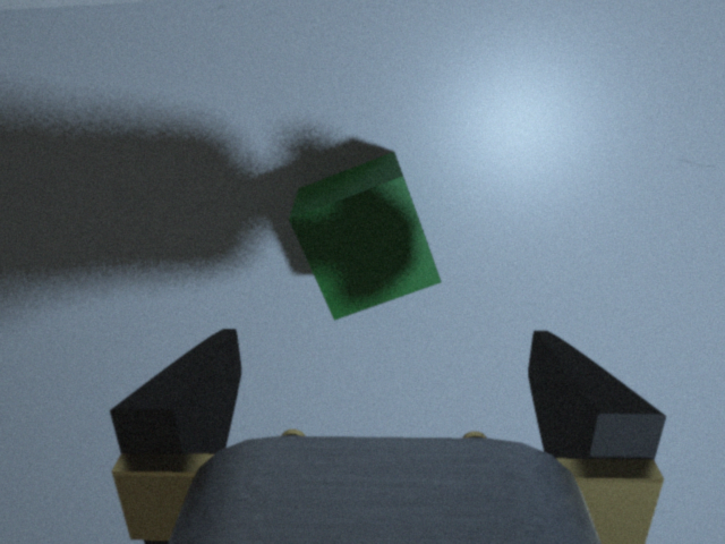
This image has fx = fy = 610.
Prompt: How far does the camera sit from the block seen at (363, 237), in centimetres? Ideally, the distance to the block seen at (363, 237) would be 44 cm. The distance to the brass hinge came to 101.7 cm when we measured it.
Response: approximately 23.4 cm

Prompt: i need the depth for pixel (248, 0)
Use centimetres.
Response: approximately 24.3 cm

